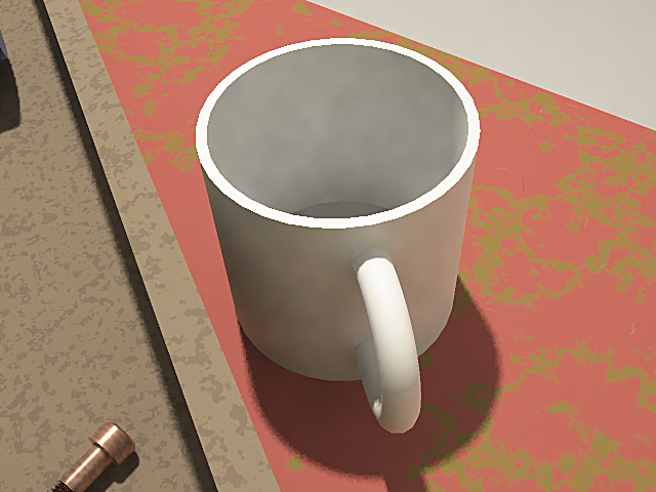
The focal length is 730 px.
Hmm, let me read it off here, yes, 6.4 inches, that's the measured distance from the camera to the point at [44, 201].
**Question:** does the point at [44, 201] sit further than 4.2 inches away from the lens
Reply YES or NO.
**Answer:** YES

